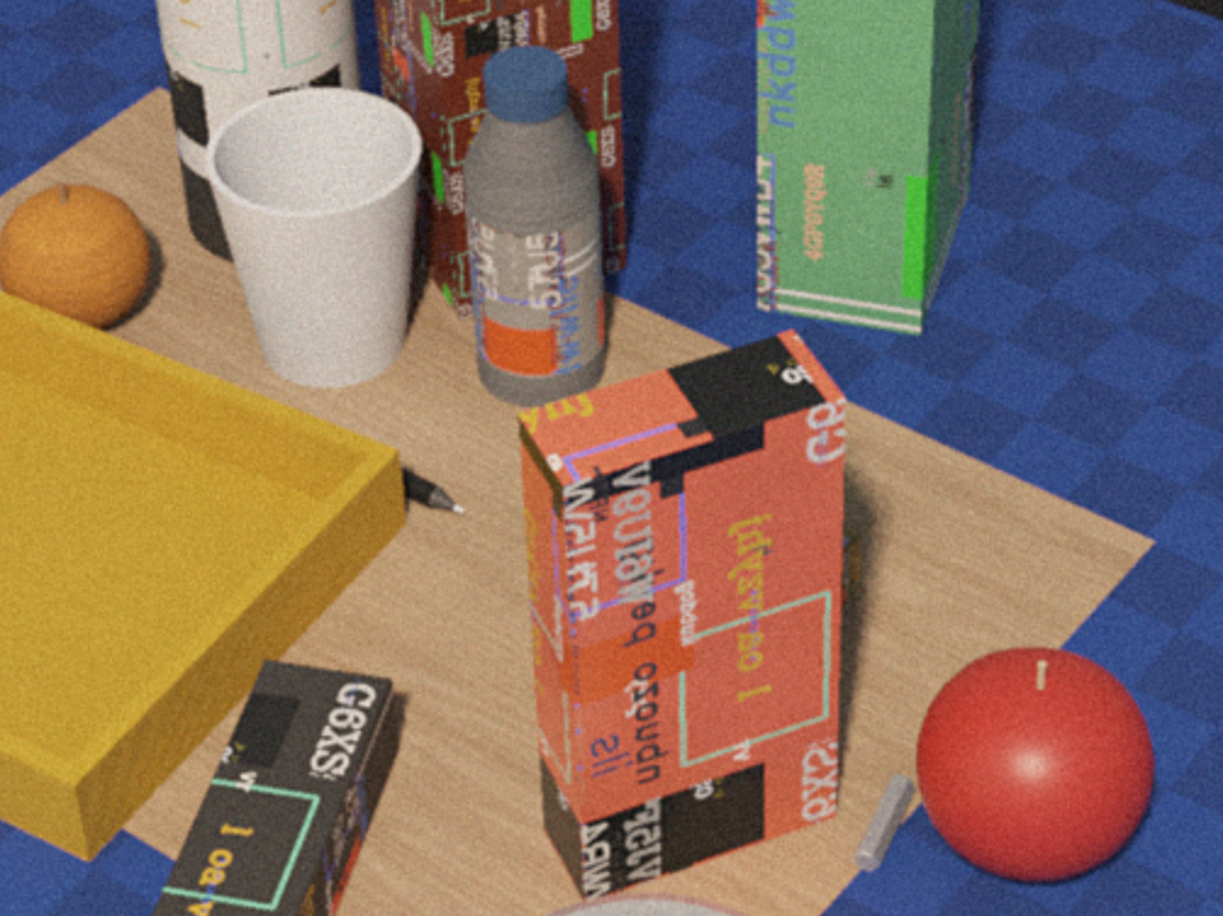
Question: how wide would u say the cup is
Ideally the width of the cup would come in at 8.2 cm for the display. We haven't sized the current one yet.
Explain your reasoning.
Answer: Depth: about 119.7 cm
Edges: (237, 263), (414, 209)
Apparent span = sqrt((414 - 237)^2 + (263 - 209)^2) = 185 px
Focal length: about 3220 px
Real span = depth * apparent span / focal length = 119.7 * 185 / 3220 = 6.9 cm
